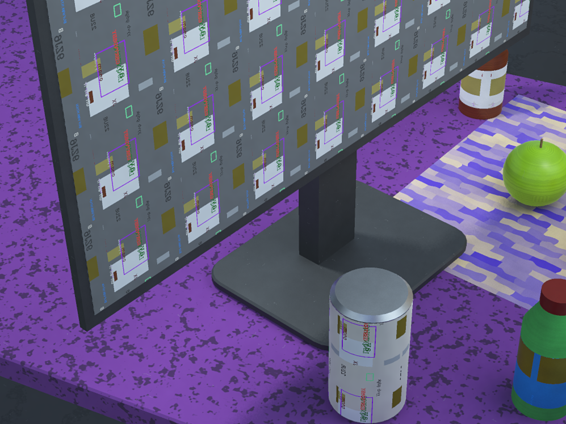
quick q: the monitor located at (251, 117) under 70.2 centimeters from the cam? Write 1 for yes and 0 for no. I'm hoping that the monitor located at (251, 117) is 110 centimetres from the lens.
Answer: 0
